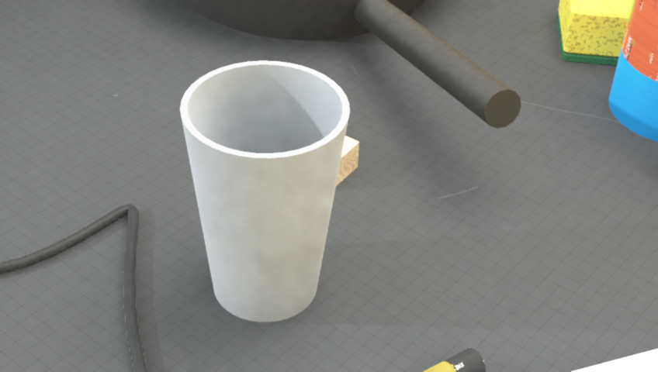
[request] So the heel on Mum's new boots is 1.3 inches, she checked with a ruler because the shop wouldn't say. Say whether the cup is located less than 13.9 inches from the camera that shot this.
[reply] no
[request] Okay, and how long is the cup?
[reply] 4.9 inches
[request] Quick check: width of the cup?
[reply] 2.5 inches
